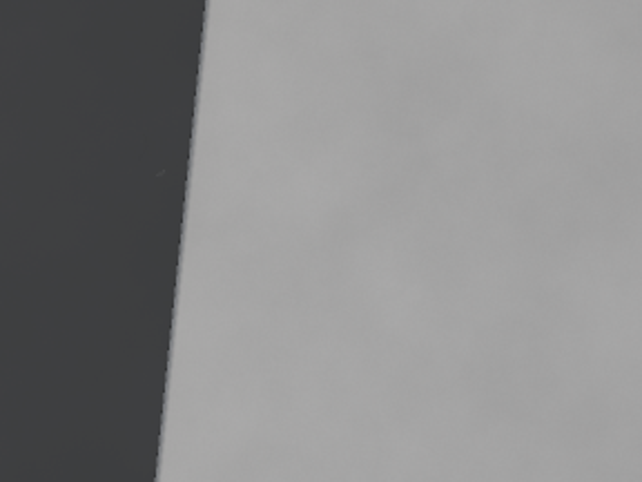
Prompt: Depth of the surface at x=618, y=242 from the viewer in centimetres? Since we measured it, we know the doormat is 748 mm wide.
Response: 33.5

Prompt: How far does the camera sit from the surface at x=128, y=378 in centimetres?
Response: 32.2

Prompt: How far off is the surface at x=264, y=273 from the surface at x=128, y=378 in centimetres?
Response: 5.3

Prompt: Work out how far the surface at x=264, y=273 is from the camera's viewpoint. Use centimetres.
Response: 32.8

